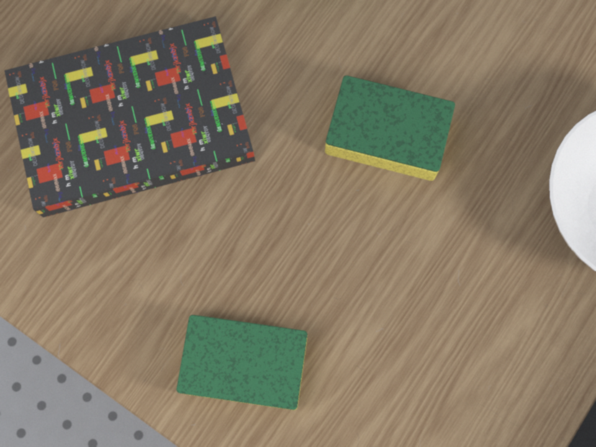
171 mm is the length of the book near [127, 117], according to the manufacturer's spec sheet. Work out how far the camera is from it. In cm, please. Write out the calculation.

Real span ≈ 17.1 cm (as stated)
Edges: (19, 144), (236, 89)
Span in the image = √((236 - 19)² + (144 - 89)²) = 224 px
Focal length ≈ 820 px
Depth = focal length · real span / span in the image = 820 · 17.1 / 224 = 62.6 cm
